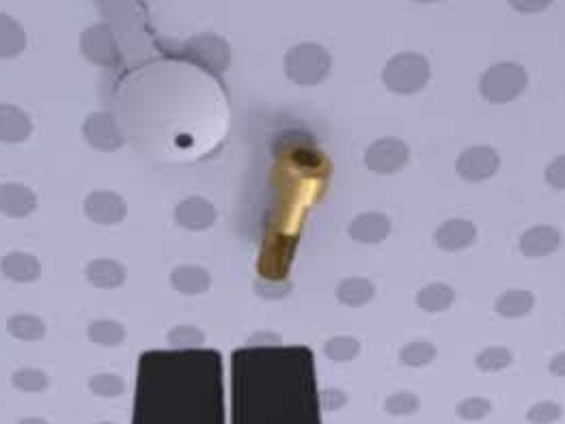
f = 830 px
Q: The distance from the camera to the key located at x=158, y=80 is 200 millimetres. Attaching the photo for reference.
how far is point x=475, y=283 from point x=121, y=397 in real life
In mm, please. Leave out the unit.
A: 122
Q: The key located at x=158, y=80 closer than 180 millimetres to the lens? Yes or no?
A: no
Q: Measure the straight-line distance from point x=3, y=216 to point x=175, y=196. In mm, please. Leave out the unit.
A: 49
